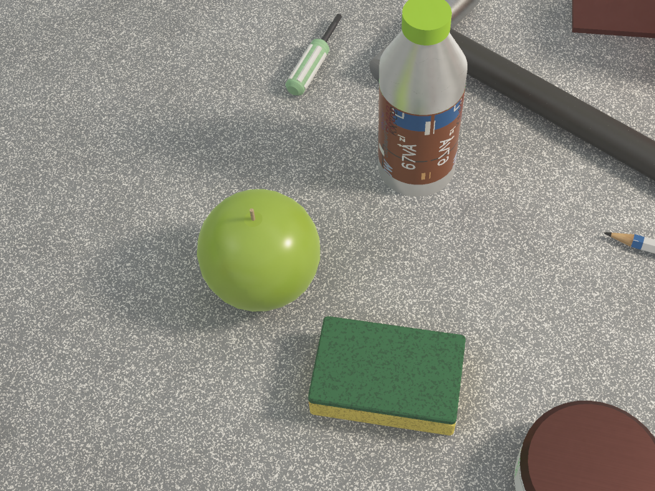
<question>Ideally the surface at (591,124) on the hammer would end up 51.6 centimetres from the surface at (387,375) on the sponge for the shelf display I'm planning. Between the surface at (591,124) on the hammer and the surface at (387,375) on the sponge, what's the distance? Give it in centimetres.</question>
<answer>~25 centimetres</answer>
